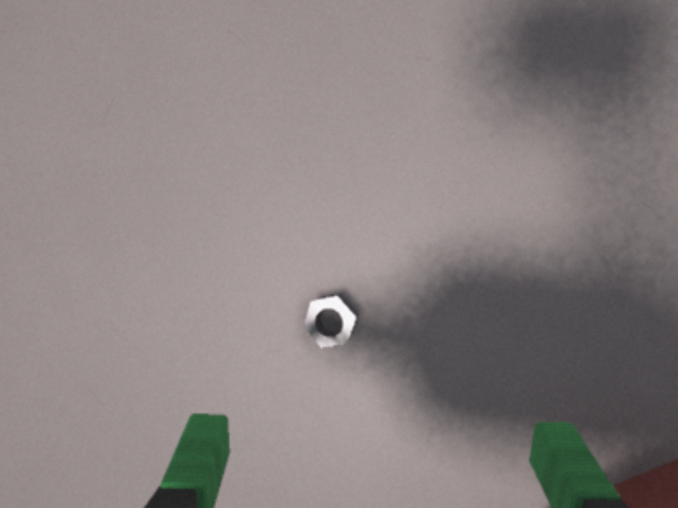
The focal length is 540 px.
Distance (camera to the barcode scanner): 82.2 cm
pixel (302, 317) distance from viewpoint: 19.3 cm.
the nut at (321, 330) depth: 18.7 cm.
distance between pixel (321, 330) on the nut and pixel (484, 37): 11.1 cm.
